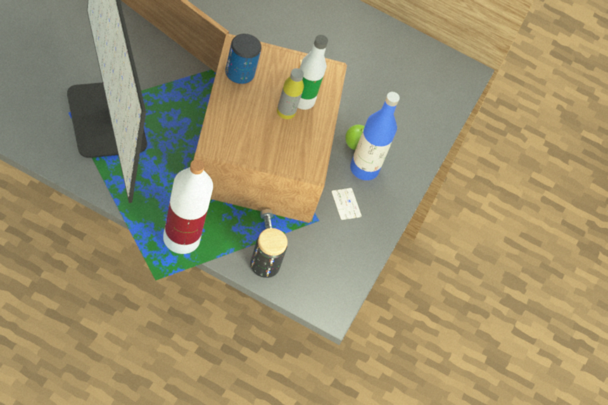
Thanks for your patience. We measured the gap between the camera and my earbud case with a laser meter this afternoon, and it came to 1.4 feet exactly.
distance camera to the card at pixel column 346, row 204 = 11 feet
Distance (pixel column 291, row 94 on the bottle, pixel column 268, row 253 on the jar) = 1.3 feet
